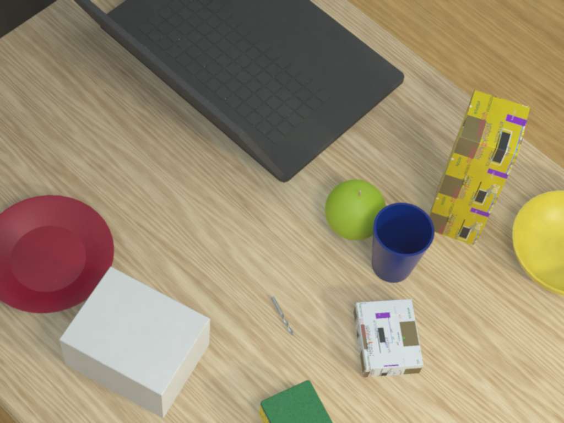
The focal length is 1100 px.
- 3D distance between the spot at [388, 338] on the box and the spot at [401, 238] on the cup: 0.14 m
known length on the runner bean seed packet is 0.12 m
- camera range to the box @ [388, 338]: 1.29 m
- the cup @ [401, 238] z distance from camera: 1.36 m
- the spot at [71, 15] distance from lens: 1.53 m
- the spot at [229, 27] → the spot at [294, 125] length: 0.18 m
